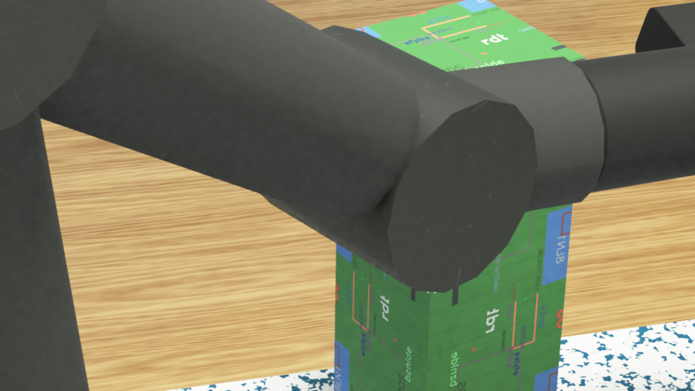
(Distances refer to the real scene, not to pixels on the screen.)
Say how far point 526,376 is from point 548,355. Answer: Approx. 0.5 in.
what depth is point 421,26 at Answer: Approx. 30.2 in.
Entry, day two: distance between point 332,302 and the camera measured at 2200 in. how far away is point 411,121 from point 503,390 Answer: Approx. 9.1 in.
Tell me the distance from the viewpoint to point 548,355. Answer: Approx. 31.9 in.
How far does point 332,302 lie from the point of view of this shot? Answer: I think there's been a mix-up: it looks like 101.7 in, not 2200 in.
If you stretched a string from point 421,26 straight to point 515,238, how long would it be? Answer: Approx. 3.6 in.
